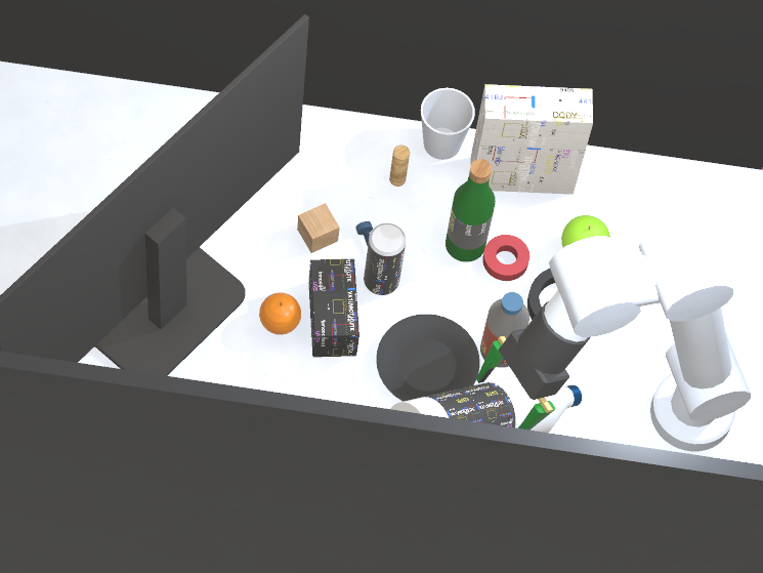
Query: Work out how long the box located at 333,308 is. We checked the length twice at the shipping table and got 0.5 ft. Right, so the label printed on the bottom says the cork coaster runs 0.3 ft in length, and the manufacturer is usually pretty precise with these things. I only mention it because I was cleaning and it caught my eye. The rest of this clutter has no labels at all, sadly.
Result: 0.5 ft
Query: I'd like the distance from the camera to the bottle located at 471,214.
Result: 13 ft
